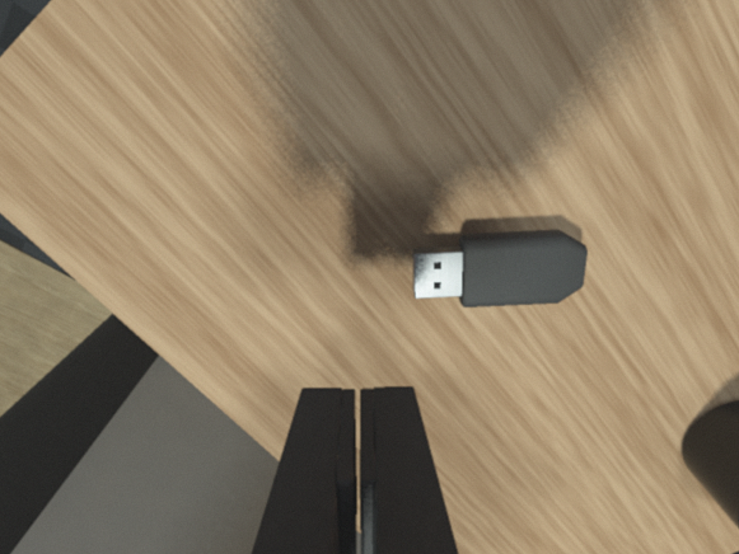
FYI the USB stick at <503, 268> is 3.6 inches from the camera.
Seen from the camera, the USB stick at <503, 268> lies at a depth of 3.6 inches.
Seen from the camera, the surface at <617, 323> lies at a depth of 4.1 inches.
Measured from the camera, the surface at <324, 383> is 4.3 inches away.
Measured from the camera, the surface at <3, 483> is 11.5 inches away.
